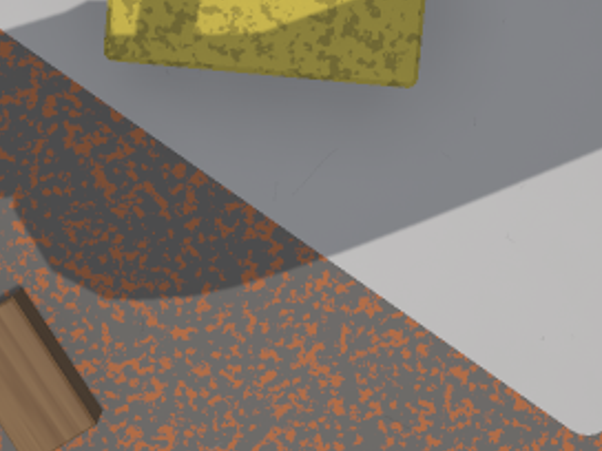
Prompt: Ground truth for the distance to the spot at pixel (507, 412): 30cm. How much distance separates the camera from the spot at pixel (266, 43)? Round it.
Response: around 25cm

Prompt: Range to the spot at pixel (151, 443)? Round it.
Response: around 30cm

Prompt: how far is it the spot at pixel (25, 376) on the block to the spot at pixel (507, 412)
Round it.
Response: around 15cm

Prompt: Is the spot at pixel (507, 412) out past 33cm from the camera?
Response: no

